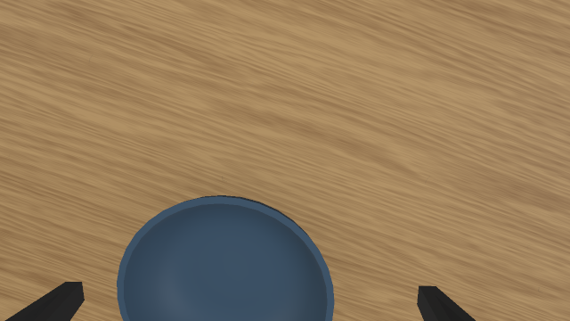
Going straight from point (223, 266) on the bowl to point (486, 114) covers 138 millimetres.
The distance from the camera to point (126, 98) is 199 millimetres.
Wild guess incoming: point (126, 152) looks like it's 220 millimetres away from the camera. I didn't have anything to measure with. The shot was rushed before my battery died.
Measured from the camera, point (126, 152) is 205 millimetres away.
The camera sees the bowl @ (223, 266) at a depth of 213 millimetres.
